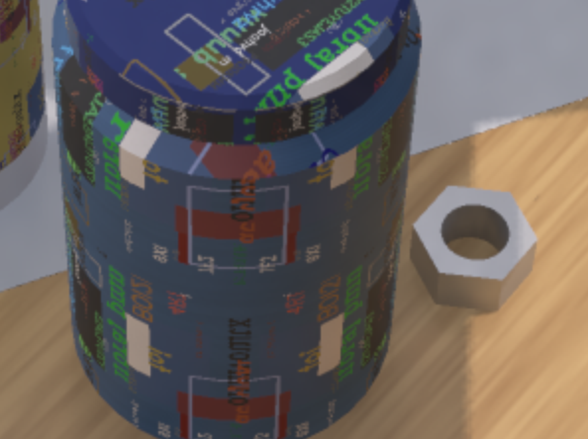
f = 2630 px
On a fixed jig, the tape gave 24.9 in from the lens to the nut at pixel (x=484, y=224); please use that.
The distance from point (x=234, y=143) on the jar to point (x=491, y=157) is 6.3 in.
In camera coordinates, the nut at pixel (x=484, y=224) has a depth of 24.9 in.
